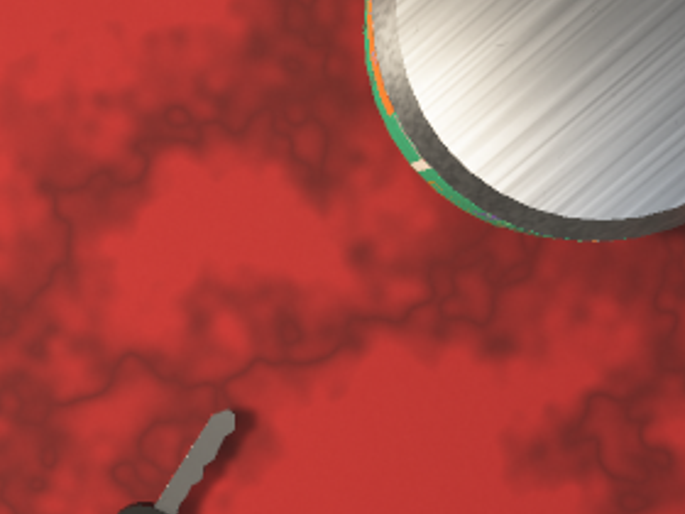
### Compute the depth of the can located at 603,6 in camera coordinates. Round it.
Around 0.2 metres.

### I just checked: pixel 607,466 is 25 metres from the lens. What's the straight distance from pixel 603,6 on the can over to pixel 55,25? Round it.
Around 0.11 metres.

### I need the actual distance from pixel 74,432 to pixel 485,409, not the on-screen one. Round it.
Around 0.09 metres.

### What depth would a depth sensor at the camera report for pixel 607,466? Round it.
That 25 metres doesn't fit this picture. I'd estimate 0.24 metres.

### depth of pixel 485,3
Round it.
Around 0.19 metres.

